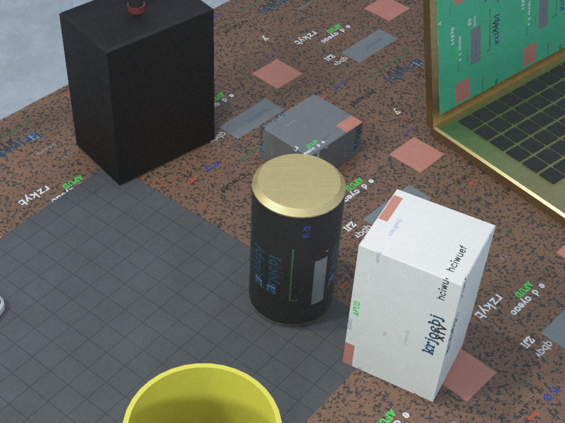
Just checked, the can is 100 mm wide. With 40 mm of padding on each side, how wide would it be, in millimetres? 180 mm
